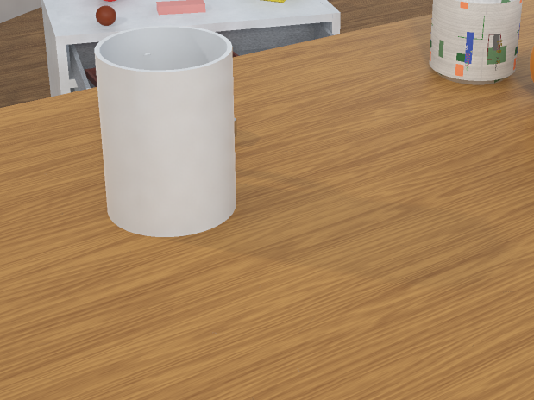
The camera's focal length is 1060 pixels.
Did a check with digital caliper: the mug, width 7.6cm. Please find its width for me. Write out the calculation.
Real span: about 7.6 cm (from the question)
No estimate is needed, so the answer is 7.6 cm.
